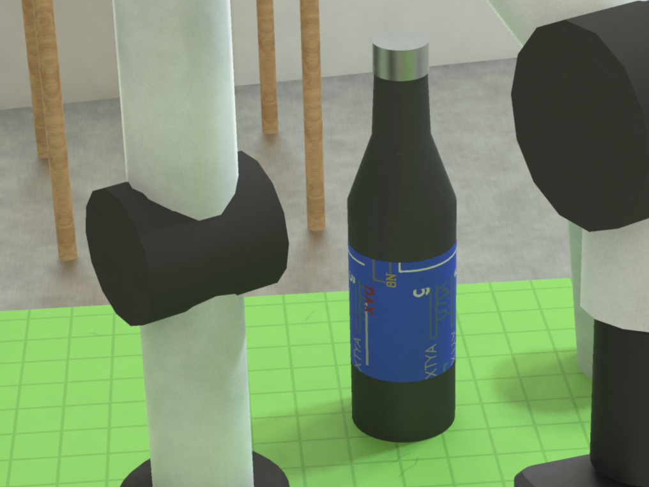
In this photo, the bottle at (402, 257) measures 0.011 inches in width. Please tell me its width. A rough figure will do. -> I think there's been a mix-up: it looks like 2 inches, not 0.011 inches.
